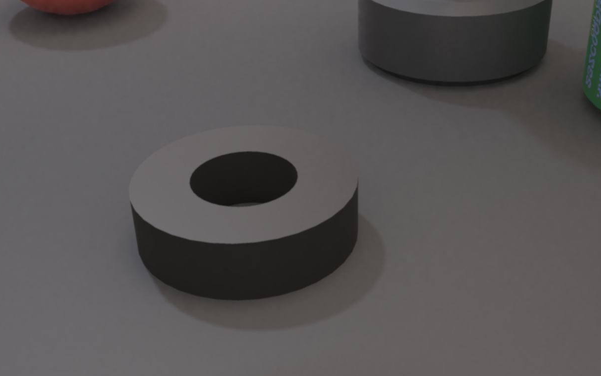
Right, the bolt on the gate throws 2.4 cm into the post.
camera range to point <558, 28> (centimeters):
40
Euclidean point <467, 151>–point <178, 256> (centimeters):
12
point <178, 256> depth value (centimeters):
23
